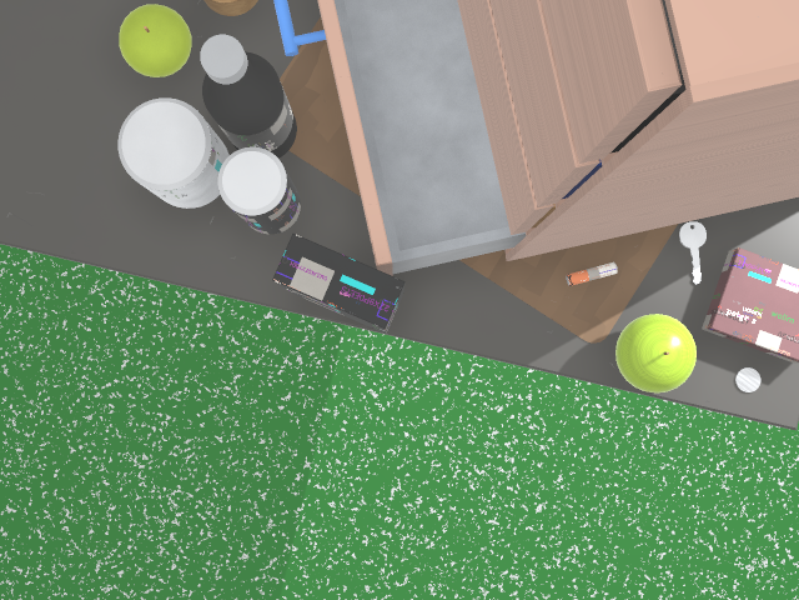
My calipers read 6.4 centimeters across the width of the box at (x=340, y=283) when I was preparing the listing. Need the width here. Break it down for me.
True size = 6.4 cm (from the question)
There's nothing to calculate: the width is 6.4 cm.
